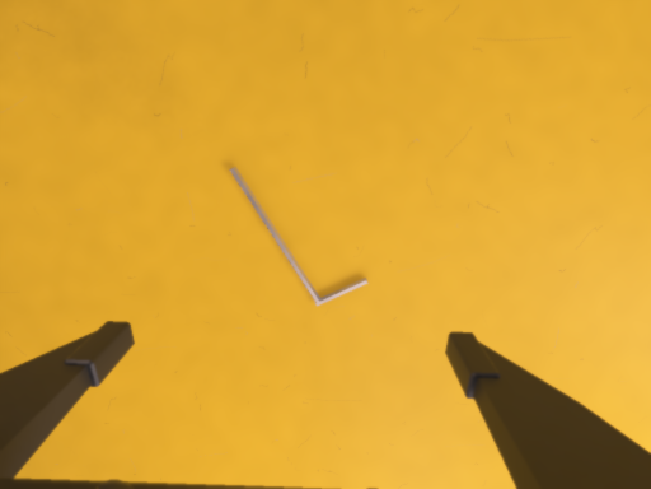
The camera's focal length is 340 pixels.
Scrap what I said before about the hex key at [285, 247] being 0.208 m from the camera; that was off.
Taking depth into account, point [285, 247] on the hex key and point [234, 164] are 0.045 m apart.
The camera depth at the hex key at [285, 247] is 0.165 m.
